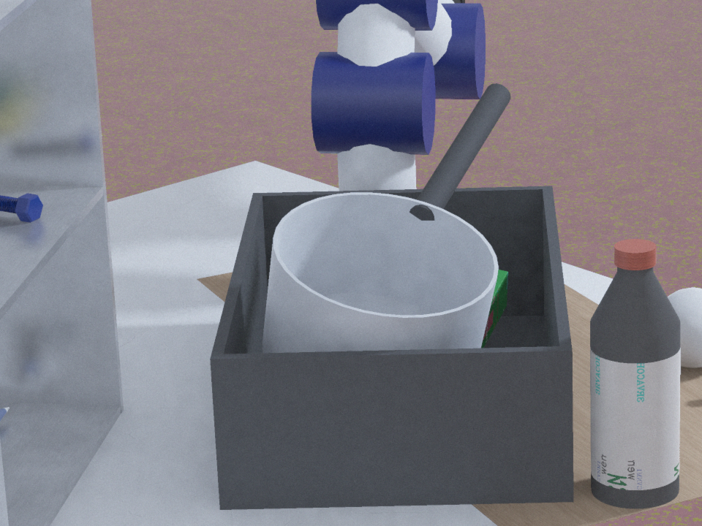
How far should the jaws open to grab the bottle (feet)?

0.2

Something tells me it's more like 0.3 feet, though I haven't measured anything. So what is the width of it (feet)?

0.2

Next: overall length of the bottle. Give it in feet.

0.7

